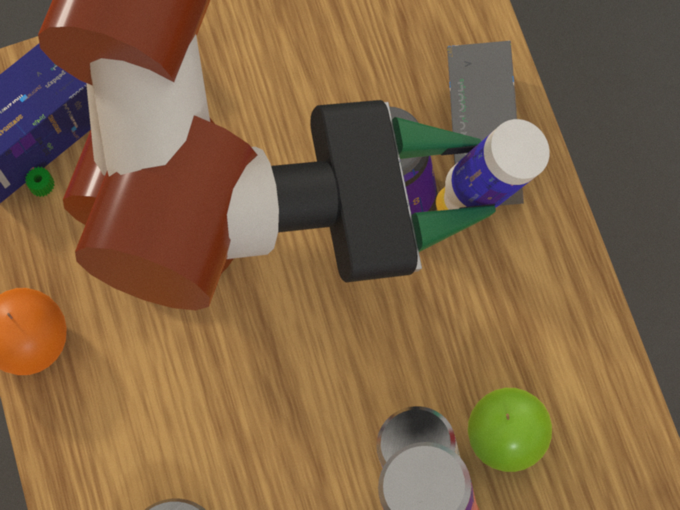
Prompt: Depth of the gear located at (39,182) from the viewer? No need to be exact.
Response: 1.9 m

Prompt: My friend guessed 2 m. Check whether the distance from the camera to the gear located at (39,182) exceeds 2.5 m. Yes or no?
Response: no

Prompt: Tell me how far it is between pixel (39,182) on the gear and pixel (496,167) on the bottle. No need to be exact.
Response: 0.6 m

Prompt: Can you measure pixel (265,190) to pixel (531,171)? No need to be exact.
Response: 0.2 m

